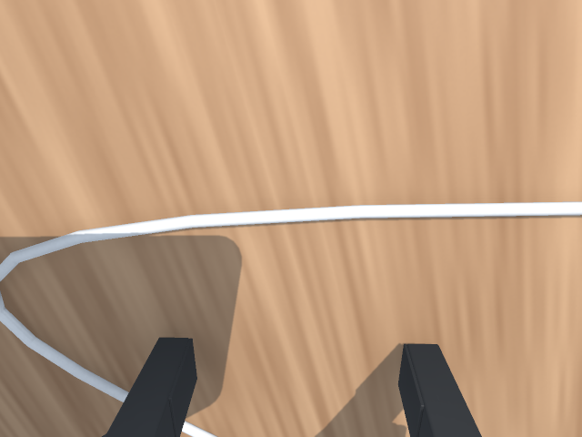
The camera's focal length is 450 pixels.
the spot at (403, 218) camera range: 10.4 cm
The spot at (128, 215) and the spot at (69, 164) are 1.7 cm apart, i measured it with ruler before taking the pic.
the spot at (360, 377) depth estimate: 12.6 cm
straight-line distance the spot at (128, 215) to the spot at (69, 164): 1.7 cm
